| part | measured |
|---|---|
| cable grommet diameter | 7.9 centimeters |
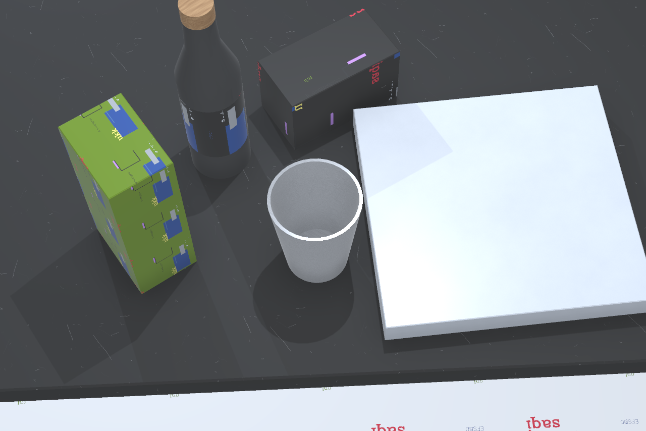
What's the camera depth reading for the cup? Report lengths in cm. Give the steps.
Physical size: about 7.9 cm
Opposite edges: (277, 234), (362, 202)
Size in pixels = sqrt((362 - 277)^2 + (234 - 202)^2) = 91 px
Focal length: about 1130 px
Depth = focal length * physical size / size in pixels = 1130 * 7.9 / 91 = 98.1 cm
